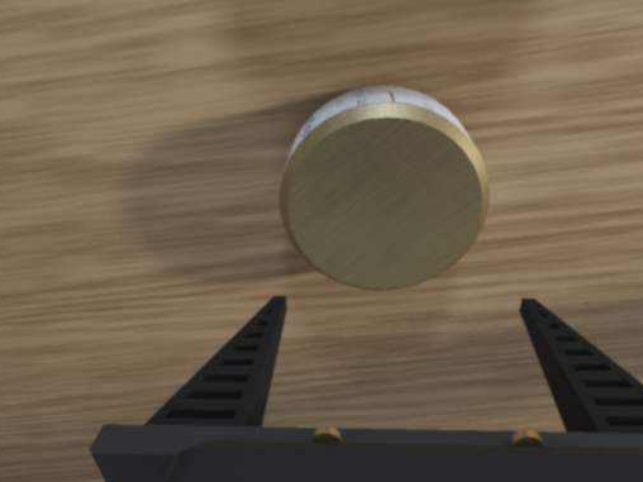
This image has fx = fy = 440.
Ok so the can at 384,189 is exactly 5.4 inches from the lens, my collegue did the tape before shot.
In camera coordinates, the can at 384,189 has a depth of 5.4 inches.
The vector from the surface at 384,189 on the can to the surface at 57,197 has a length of 5.1 inches.
